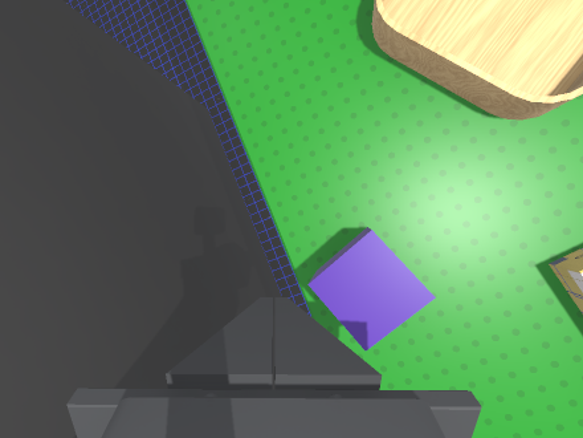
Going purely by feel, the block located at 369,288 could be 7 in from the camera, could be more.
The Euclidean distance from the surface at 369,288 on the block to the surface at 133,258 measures 17 in.
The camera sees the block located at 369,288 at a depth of 6.5 in.
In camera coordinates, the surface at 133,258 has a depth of 18.9 in.
